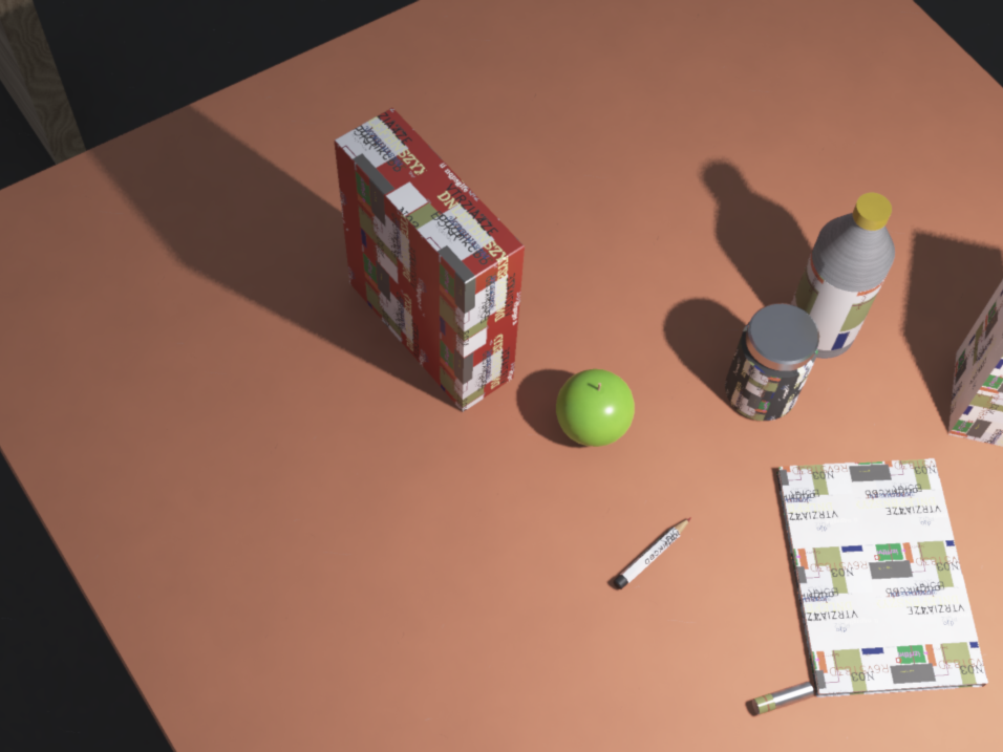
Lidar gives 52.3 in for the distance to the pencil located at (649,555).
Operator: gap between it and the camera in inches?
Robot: 52.3 in
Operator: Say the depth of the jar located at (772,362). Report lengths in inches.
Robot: 51.7 in
